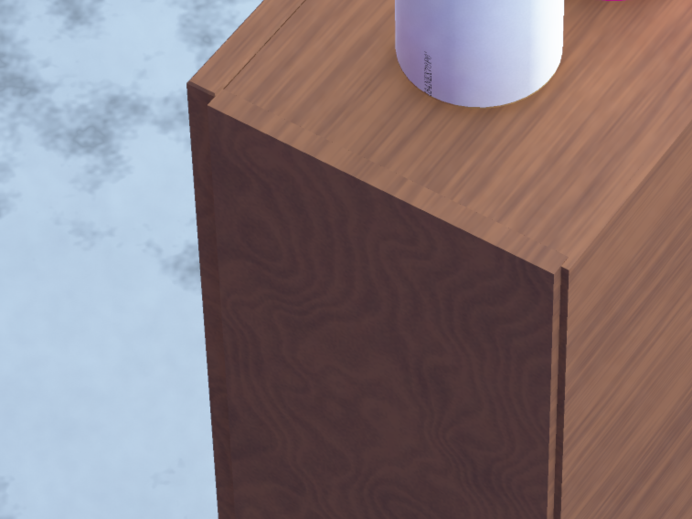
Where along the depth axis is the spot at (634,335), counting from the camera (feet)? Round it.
Looks like 5 ft.
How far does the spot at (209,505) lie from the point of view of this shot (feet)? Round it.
Around 7 ft.
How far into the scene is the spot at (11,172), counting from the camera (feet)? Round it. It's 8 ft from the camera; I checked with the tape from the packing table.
You said it's 8 ft.
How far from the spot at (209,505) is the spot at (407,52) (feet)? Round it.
I get 2 ft.
